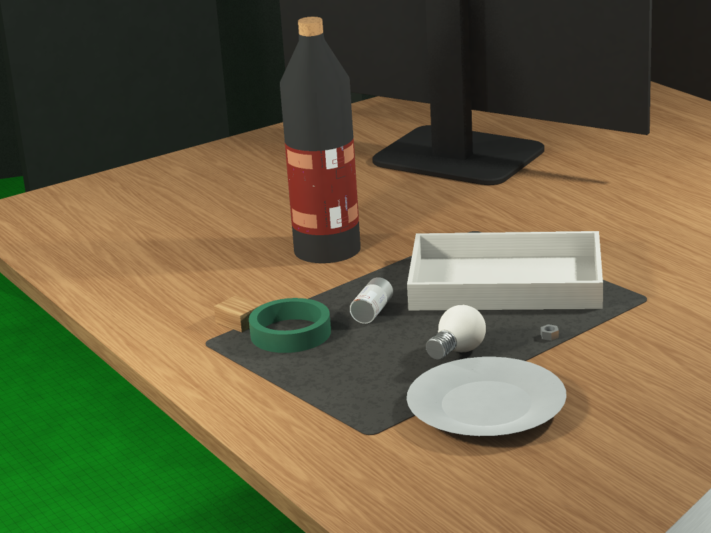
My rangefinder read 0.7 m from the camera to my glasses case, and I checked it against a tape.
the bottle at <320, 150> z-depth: 2 m
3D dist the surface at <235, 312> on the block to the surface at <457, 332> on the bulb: 0.3 m
